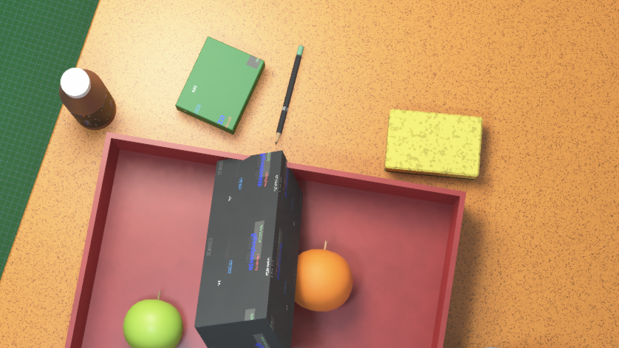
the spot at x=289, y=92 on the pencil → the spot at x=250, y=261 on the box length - 26 cm
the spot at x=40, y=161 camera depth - 234 cm
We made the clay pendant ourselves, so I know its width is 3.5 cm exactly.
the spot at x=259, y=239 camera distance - 138 cm
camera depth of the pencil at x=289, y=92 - 155 cm
